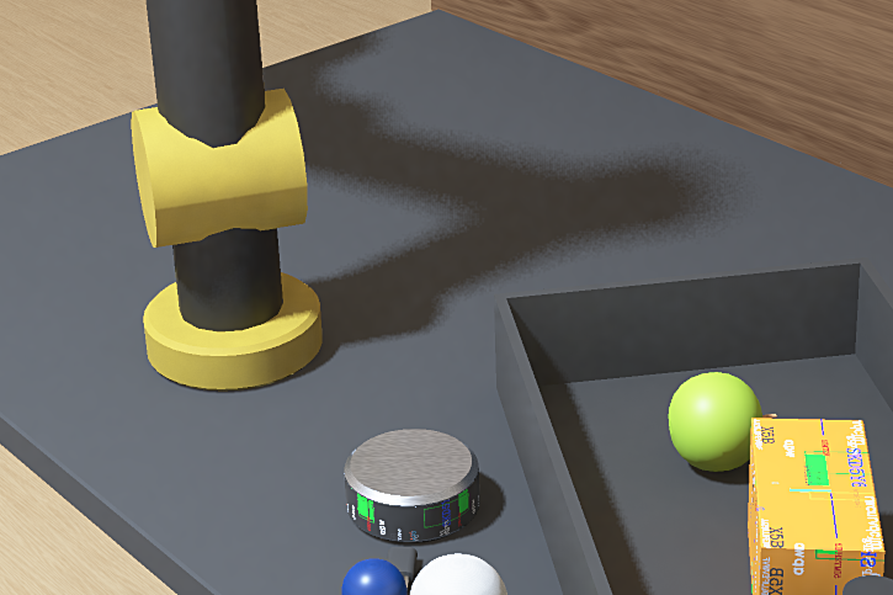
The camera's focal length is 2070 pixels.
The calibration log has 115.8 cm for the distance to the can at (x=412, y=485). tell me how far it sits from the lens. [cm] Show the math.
Distance from the camera = 115.8 cm (from the question)
No estimate is needed, so the answer is 115.8 cm.
